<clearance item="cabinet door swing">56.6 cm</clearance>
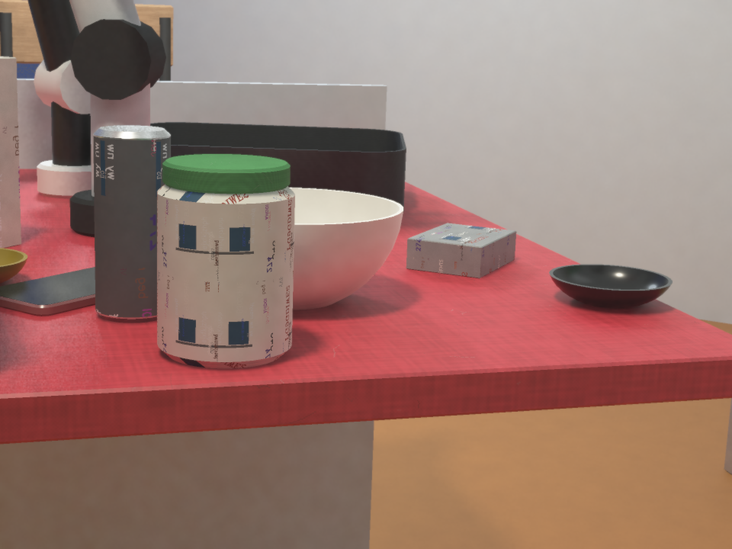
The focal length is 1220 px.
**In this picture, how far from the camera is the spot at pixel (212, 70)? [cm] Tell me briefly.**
The spot at pixel (212, 70) sits about 427.7 cm away.

